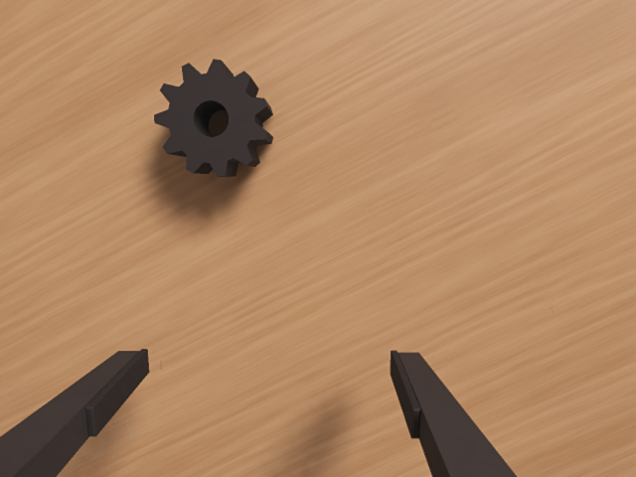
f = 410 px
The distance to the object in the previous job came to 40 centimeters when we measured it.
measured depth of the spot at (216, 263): 14.6 centimeters
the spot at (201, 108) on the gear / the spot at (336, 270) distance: 6.9 centimeters
